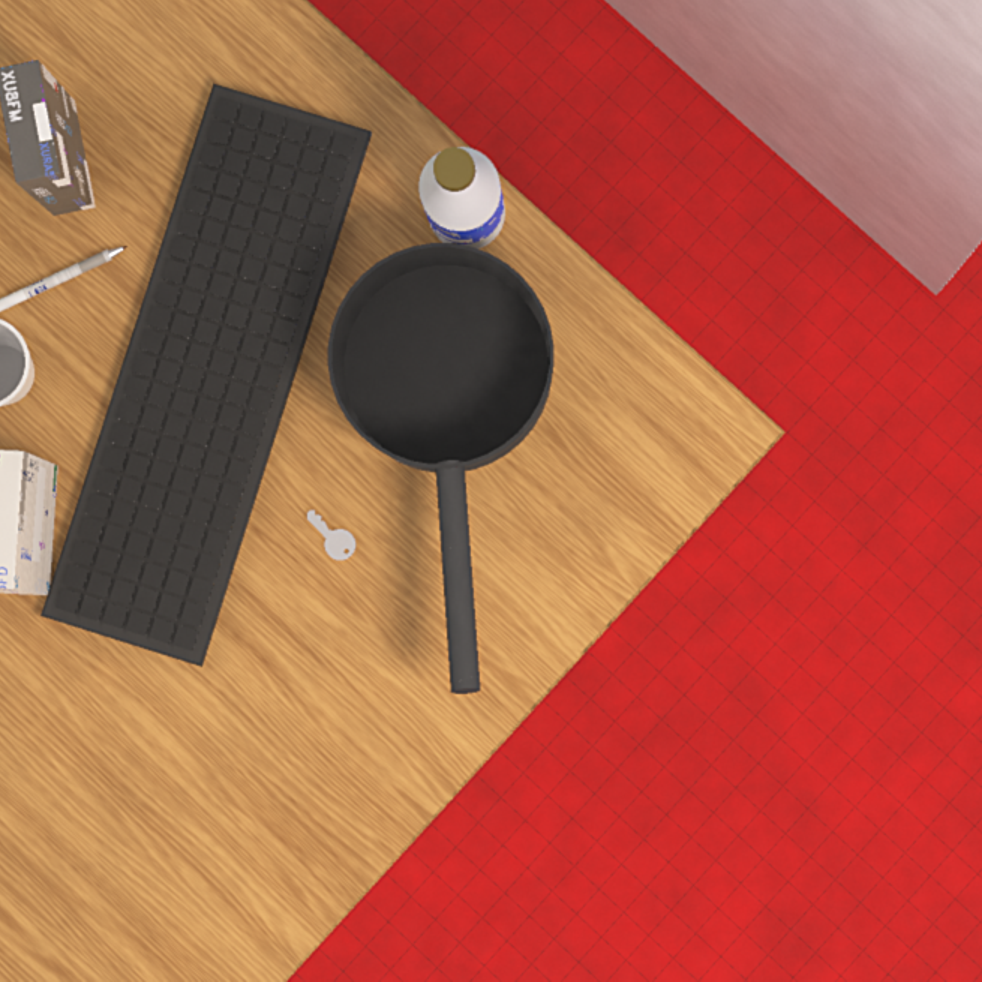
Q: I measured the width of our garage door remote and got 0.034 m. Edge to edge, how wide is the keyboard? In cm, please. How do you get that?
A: Distance from the camera ≈ 268.5 cm
Edges: (128, 349), (287, 399)
Apparent span = √((287 − 128)² + (399 − 349)²) = 167 px
Focal length ≈ 3470 px
Real span = distance from the camera × apparent span ÷ focal length = 268.5 × 167 ÷ 3470 = 12.9 cm
